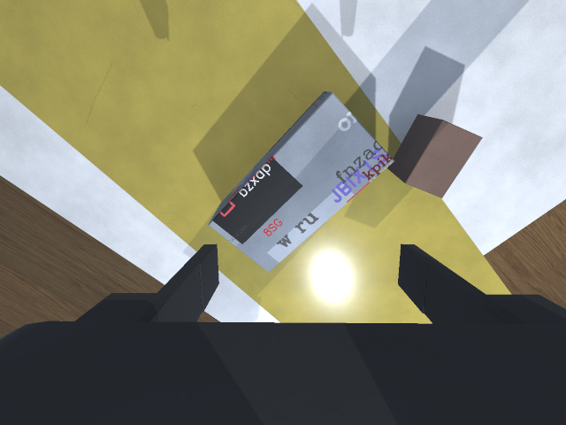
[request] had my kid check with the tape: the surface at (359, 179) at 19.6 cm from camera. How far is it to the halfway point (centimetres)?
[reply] 9.8 centimeters
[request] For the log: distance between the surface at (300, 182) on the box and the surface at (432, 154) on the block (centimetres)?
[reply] Around 9.3 centimeters
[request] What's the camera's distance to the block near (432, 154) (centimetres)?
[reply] Around 19.4 centimeters
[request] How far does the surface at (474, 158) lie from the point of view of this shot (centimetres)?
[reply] Around 23.6 centimeters
